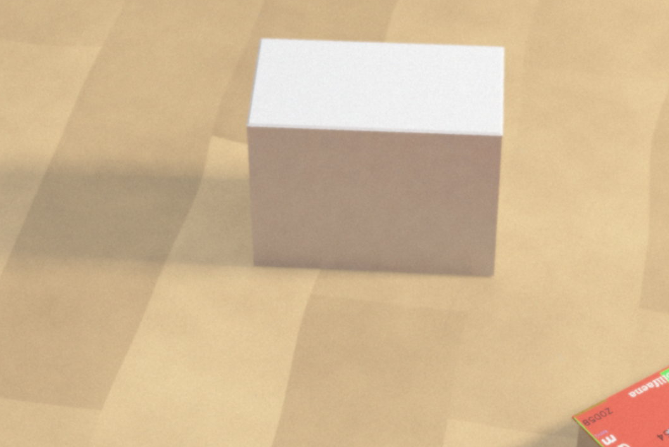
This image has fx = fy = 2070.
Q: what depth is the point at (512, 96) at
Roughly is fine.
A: The distance between the lens and the point at (512, 96) is 32 in.
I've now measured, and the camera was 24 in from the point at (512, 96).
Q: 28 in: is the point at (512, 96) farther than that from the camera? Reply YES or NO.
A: NO
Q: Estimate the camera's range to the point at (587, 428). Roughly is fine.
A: The depth of the point at (587, 428) is 19 in.
